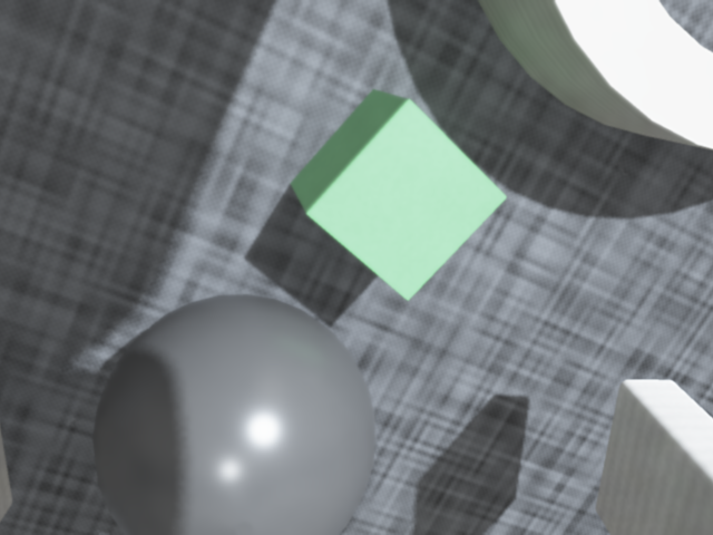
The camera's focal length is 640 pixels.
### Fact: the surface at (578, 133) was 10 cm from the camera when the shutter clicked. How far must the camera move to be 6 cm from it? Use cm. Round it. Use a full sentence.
That comes to 4 cm.

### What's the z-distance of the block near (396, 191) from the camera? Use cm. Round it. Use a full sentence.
The distance from the camera to the block near (396, 191) is 8 cm.

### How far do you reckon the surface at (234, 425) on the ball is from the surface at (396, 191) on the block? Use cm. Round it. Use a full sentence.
As the crow flies, the surface at (234, 425) on the ball to the surface at (396, 191) on the block is 3 cm.

